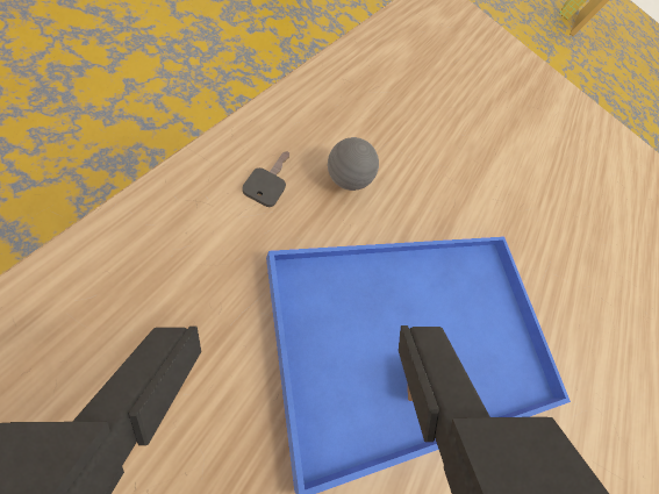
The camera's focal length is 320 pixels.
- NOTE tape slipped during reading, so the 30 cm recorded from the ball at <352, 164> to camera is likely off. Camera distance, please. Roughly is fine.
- around 23 cm
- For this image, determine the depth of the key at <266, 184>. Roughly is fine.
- around 24 cm
